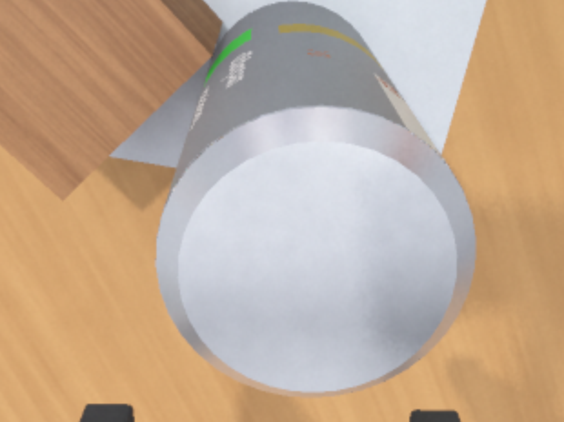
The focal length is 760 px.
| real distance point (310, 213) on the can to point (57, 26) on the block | 98 millimeters |
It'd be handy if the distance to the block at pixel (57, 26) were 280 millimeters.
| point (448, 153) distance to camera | 256 millimeters |
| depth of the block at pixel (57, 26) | 185 millimeters |
